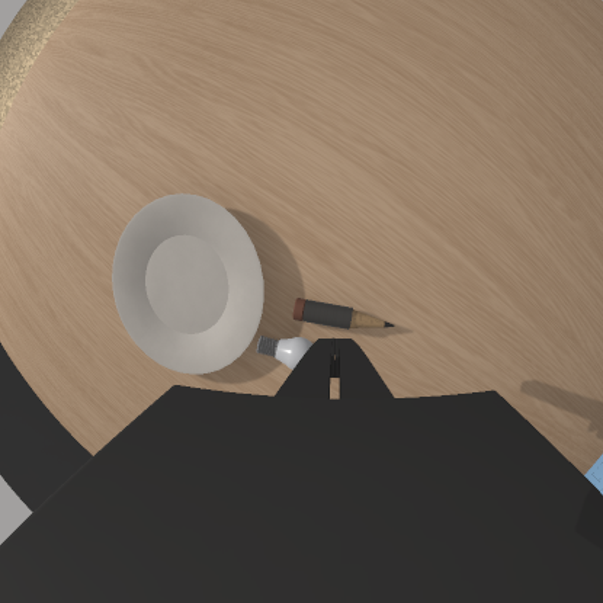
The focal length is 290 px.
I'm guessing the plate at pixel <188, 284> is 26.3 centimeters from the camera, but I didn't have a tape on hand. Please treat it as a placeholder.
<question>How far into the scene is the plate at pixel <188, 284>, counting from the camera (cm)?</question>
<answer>~25.9 centimeters</answer>
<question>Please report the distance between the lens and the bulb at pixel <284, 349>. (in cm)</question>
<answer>~23.9 centimeters</answer>
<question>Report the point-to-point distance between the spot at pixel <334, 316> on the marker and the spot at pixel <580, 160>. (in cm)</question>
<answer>~32.5 centimeters</answer>
